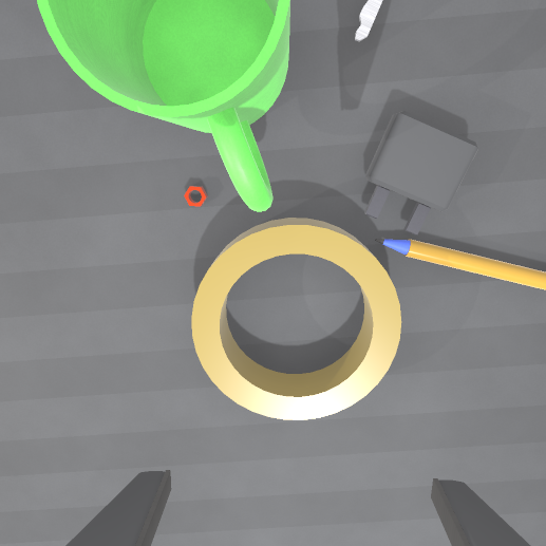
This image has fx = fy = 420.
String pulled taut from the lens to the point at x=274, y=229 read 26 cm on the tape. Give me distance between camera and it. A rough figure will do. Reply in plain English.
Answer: I'll go with the given 26 cm.
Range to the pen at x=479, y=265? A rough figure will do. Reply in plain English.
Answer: The camera is 28 cm from the pen at x=479, y=265.
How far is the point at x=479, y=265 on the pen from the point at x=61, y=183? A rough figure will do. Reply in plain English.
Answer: 29 cm
